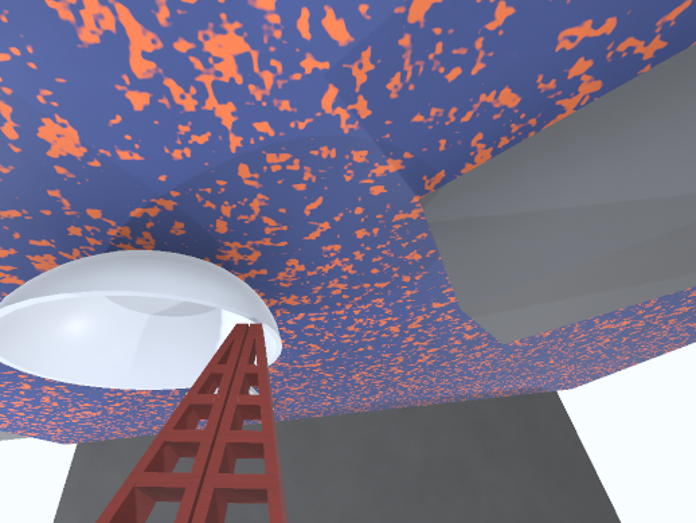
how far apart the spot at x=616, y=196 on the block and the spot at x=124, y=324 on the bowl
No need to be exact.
24 cm.
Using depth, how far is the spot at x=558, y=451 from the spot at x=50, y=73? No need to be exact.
84 cm.
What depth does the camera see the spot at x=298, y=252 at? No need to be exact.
17 cm.
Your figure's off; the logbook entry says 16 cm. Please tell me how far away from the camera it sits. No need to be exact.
16 cm.
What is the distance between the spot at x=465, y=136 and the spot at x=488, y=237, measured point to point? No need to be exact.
4 cm.
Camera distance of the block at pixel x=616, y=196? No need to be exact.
10 cm.
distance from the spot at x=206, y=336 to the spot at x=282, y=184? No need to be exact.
12 cm.
